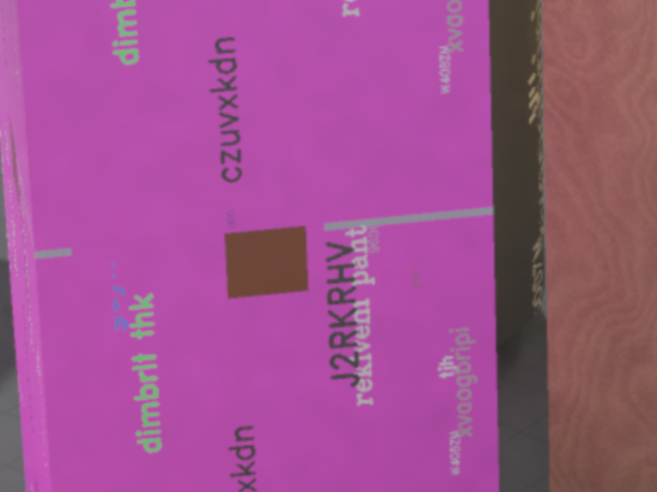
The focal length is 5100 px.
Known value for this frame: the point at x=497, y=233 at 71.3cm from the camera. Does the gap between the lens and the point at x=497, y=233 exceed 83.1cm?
No

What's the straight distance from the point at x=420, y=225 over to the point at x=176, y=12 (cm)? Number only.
4.1

